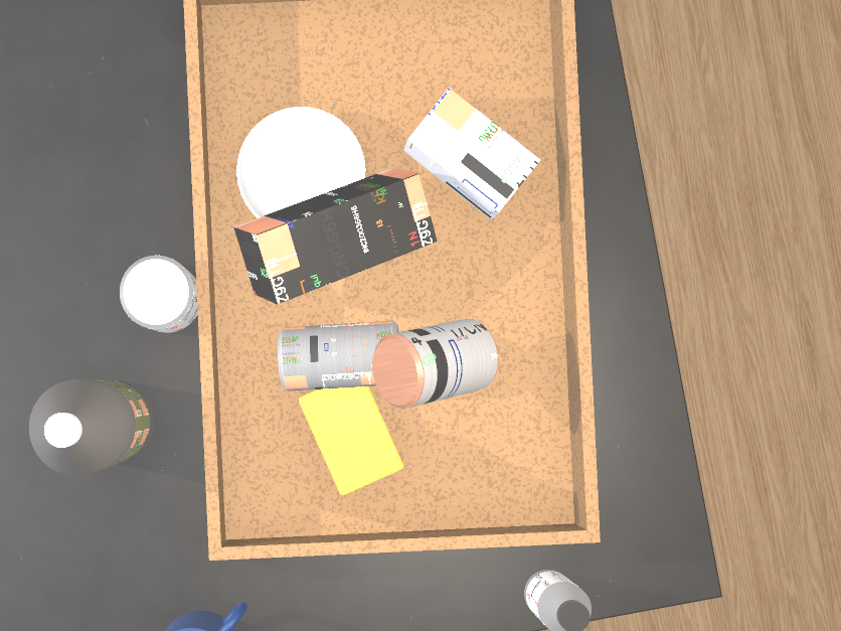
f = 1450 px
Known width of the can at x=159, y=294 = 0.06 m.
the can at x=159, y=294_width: 0.06 m
